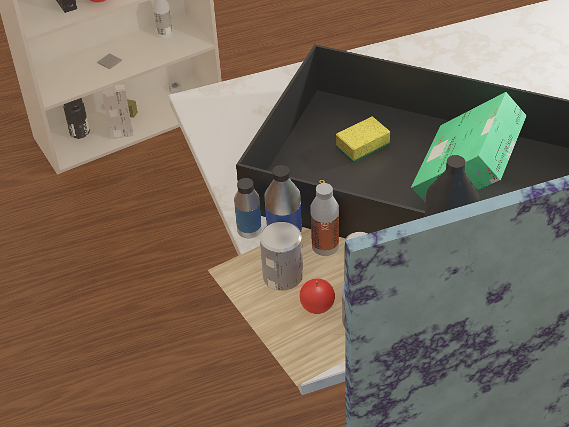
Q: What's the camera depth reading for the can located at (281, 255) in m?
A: Depth: 1.93 m.
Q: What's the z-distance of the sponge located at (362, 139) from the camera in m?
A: Somewhere near 2.22 m.
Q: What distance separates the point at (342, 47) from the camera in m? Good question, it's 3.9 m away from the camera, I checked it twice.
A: It's 3.9 m away.
